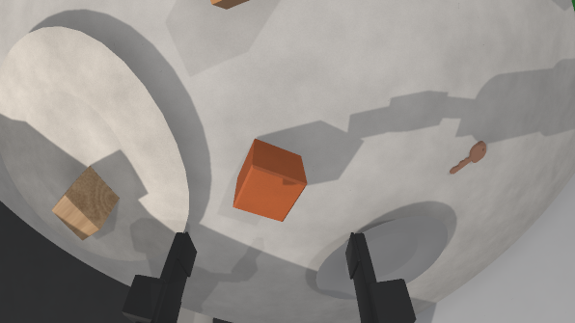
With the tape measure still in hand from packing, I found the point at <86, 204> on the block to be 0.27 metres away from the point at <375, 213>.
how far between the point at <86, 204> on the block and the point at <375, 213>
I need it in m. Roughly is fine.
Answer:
The answer is 0.27 metres.
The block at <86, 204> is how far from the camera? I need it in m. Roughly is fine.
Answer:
It's 0.15 metres away.
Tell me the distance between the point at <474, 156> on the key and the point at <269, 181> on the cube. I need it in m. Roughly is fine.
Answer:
It comes to 0.21 metres.
